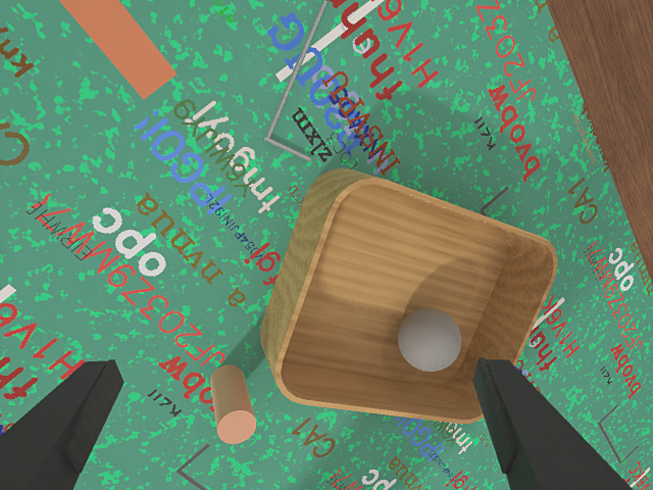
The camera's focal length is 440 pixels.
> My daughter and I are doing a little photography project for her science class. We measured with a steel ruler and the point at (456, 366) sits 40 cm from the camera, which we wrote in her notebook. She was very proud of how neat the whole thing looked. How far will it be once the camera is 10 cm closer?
Going by the figure you gave, it's 30 cm.
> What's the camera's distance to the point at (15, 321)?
That's 27.6 cm.
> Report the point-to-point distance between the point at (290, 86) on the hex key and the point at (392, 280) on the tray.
Straight line: 16.6 cm.
